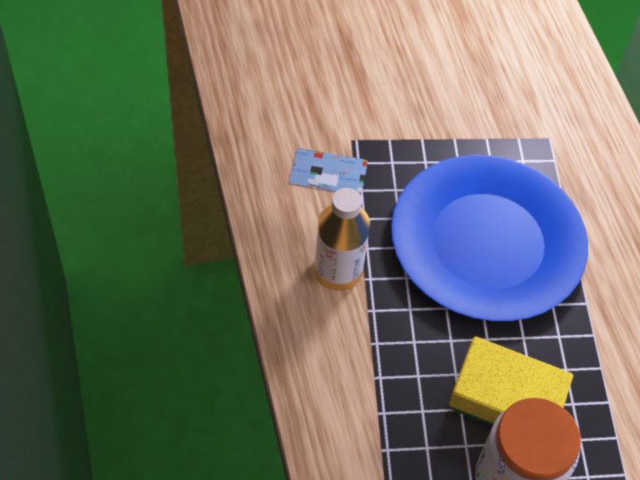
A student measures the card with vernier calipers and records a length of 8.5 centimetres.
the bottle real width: 5.3 centimetres.
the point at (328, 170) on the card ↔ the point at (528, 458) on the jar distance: 45.5 centimetres.
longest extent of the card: 8.5 centimetres.
